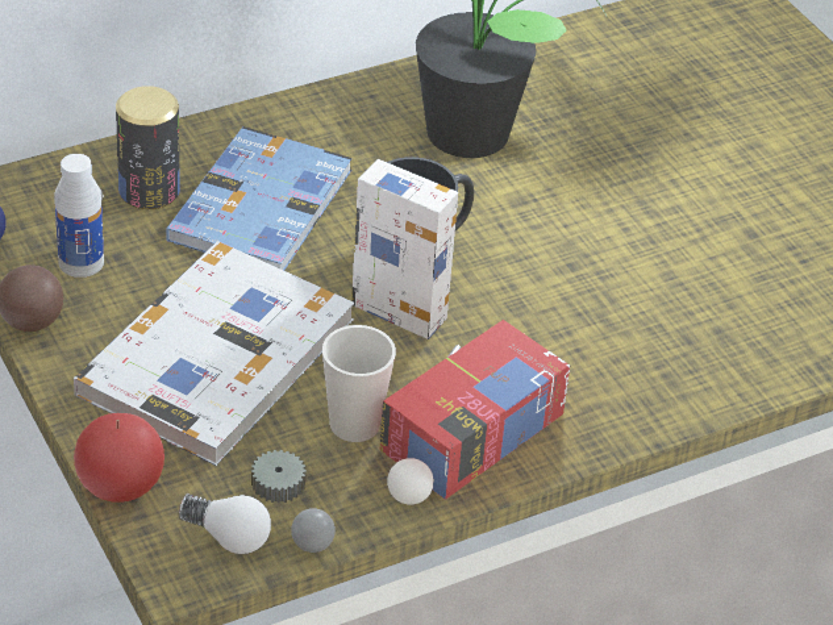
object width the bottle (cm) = 5
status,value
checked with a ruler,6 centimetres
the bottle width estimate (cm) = 6
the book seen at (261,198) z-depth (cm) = 320
